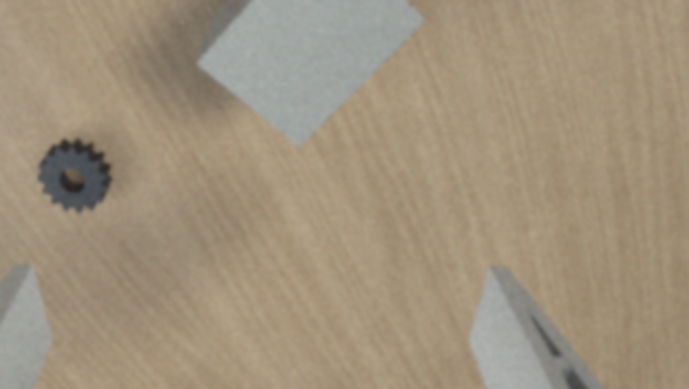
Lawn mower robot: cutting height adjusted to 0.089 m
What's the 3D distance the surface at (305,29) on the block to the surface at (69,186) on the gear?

About 0.1 m.

